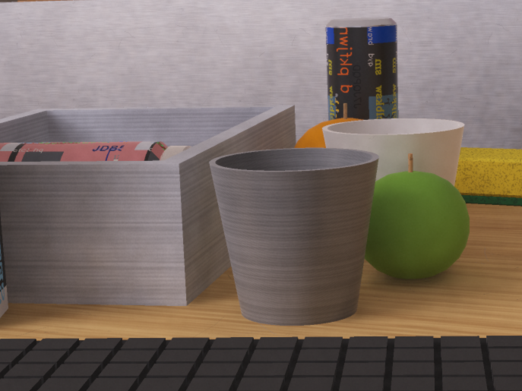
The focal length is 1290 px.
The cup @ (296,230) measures 7 centimetres across.
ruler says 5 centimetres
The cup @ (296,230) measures 5 centimetres across.
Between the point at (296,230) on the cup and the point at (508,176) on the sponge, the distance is 25 centimetres.
